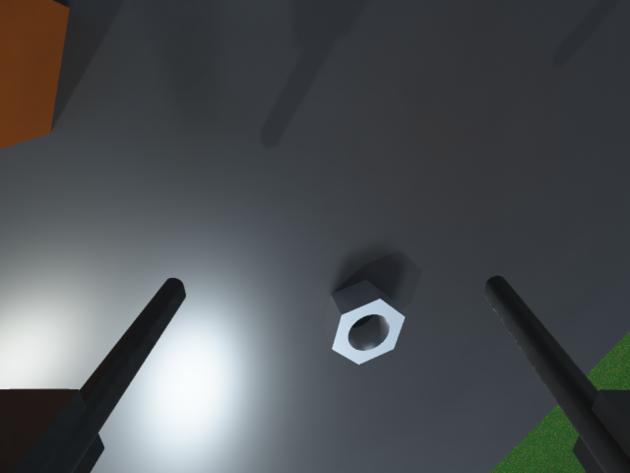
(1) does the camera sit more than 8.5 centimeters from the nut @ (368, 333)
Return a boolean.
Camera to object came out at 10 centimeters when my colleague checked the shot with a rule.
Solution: true
